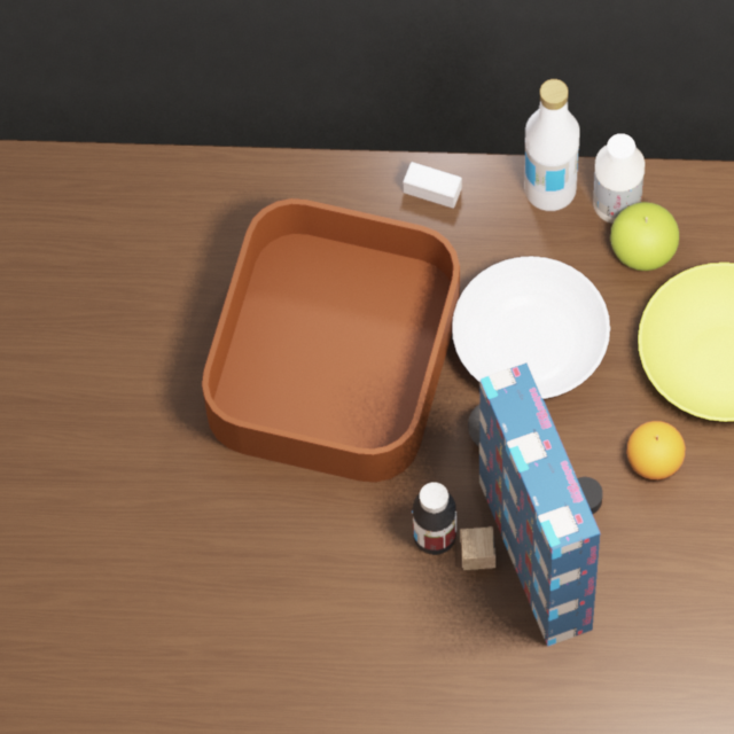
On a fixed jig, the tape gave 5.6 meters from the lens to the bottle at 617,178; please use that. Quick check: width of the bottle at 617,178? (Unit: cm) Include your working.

Depth = 560.0 cm, as given
Endpoints: (594, 177), (642, 180)
Apparent size = sqrt((642 - 594)^2 + (180 - 177)^2) = 48 px
Focal length ≈ 3910 px
True size = depth * apparent size / focal length = 560.0 * 48 / 3910 = 6.9 cm
